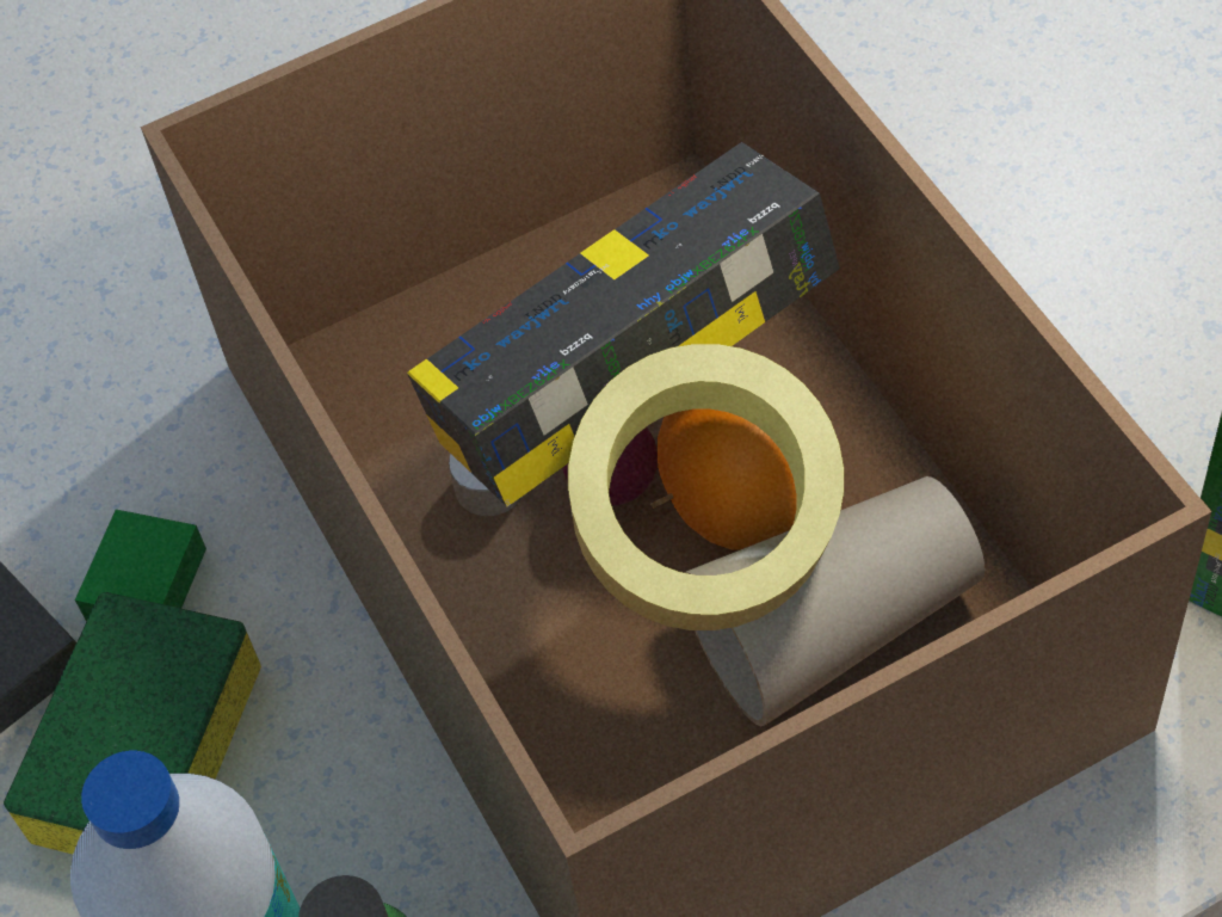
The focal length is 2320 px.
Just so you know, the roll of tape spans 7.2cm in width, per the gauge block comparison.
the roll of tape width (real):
7.2cm
